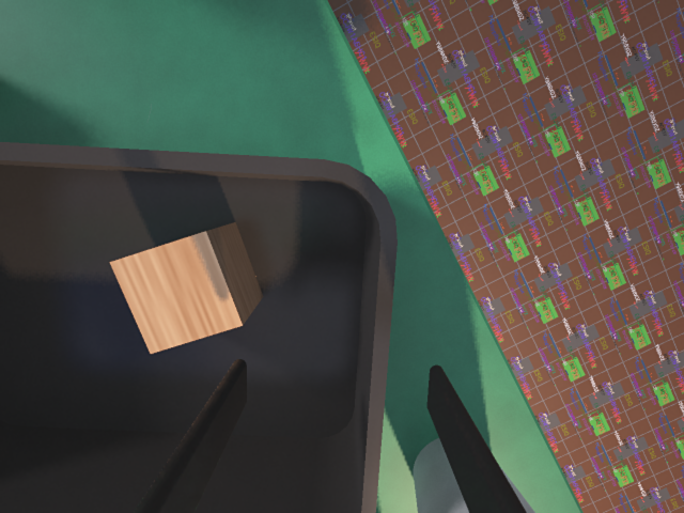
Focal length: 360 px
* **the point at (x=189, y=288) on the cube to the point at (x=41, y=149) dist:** 73 mm
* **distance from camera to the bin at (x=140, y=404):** 222 mm
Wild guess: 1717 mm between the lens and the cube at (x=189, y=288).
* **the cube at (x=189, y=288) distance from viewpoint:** 161 mm
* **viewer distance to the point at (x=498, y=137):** 813 mm
